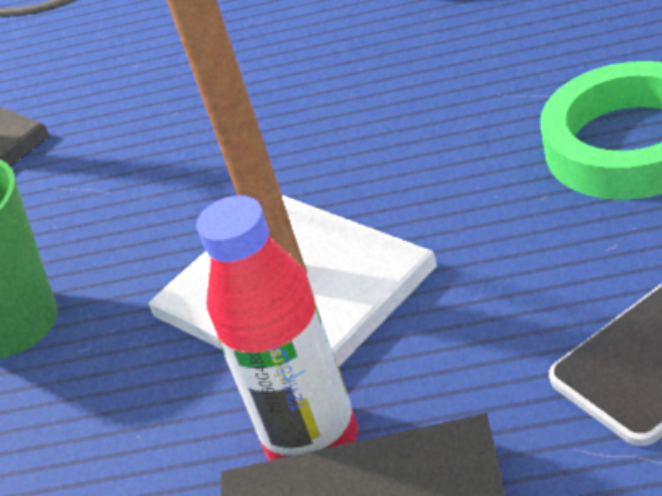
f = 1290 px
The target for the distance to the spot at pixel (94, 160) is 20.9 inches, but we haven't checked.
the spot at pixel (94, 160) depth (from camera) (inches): 36.2
